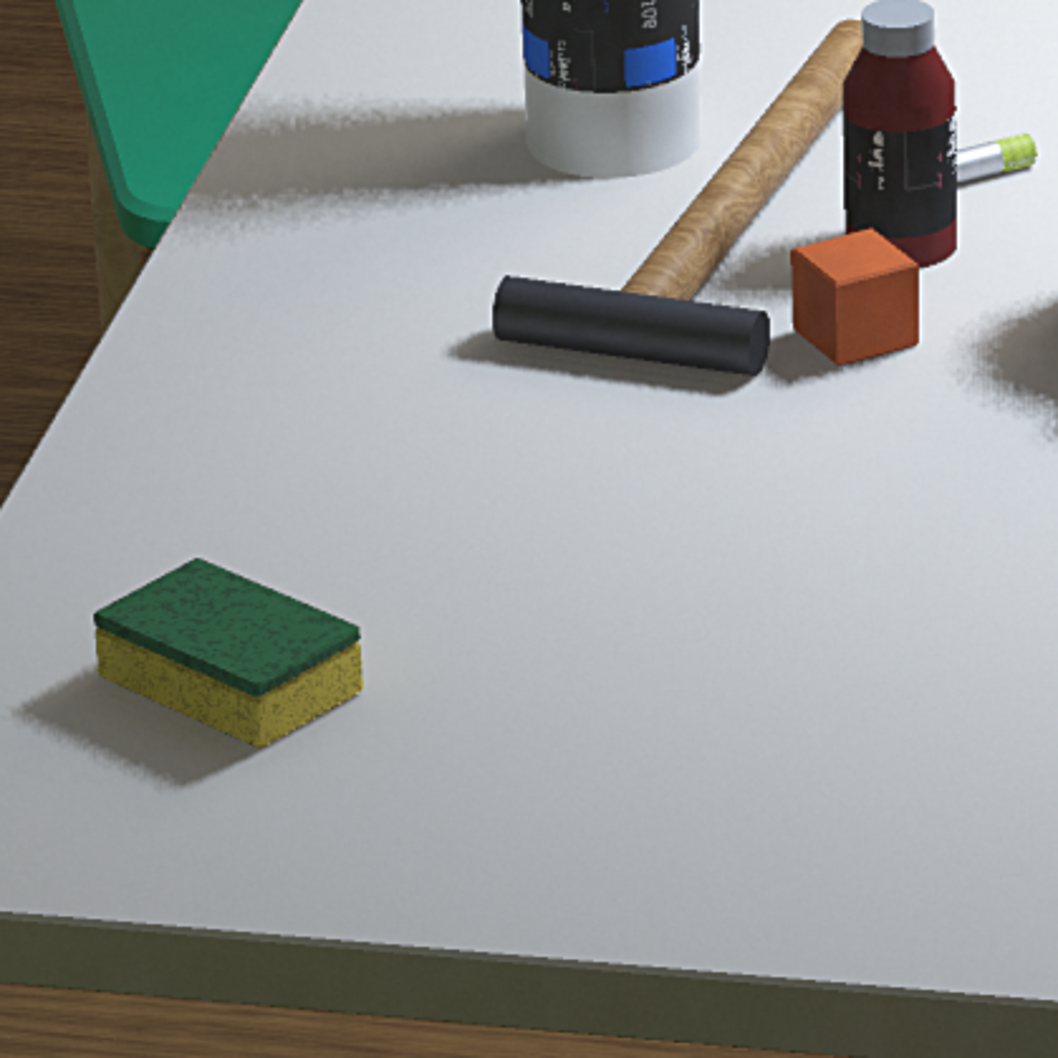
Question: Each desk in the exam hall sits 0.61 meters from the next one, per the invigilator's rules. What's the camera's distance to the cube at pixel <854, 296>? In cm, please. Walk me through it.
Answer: True size ≈ 5.2 cm
Edge pixels: (795, 312), (917, 281)
Size in the image = sqrt((917 - 795)^2 + (312 - 281)^2) = 126 px
Focal length ≈ 6510 px
Distance = focal length * true size / size in the image = 6510 * 5.2 / 126 = 268.7 cm
